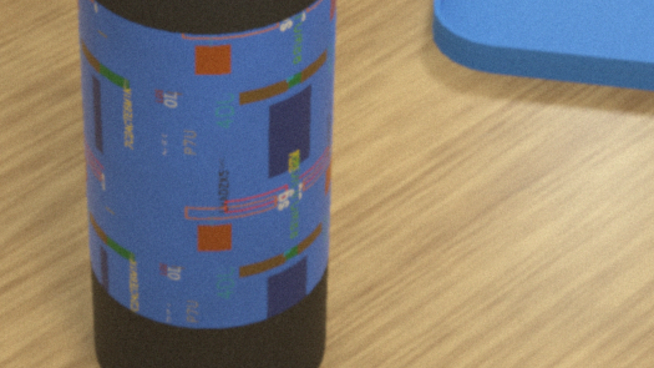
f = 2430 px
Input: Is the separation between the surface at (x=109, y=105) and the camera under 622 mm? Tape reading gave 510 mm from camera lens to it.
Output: yes
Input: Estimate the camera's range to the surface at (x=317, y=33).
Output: 504 mm
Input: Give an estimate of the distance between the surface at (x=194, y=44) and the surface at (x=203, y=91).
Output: 12 mm
